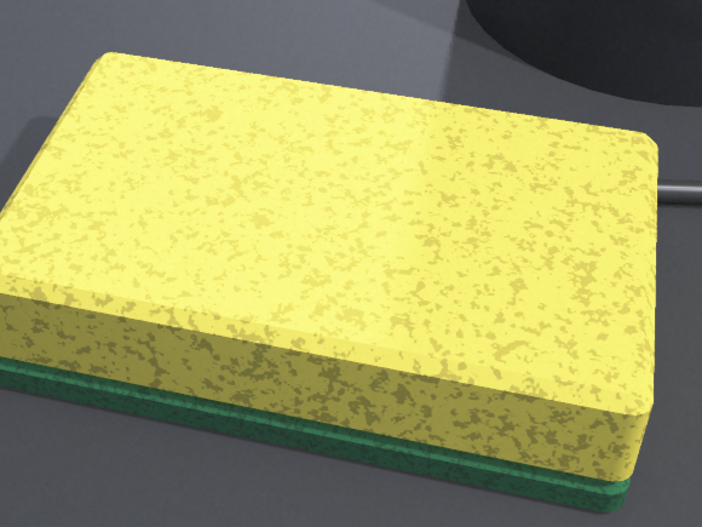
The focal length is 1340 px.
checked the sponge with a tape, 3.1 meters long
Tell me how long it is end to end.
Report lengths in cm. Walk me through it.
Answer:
3.1 meters can't be right, so I'll go by the picture.
Depth ~ 20.8 cm
Opposite edges: (13, 194), (654, 329)
Size in pixels = sqrt((654 - 13)**2 + (329 - 194)**2) = 655 px
Real size = depth * size in pixels / focal length = 20.8 * 655 / 1340 = 10.2 cm
